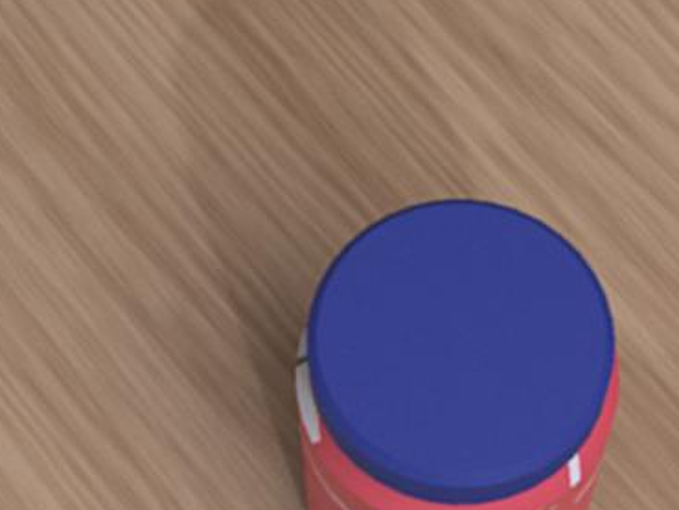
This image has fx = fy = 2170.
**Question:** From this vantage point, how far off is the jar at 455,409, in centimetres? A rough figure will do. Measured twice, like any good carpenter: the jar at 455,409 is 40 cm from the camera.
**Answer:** 40 cm

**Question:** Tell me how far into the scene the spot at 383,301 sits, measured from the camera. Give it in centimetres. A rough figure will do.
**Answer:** 41 cm

